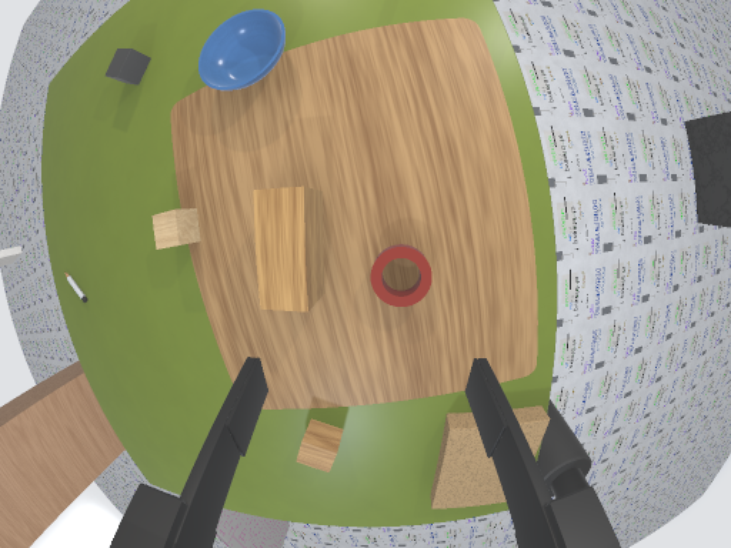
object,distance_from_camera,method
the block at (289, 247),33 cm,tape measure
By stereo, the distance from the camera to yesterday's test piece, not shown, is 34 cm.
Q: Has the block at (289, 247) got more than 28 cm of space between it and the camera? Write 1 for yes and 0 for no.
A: 1
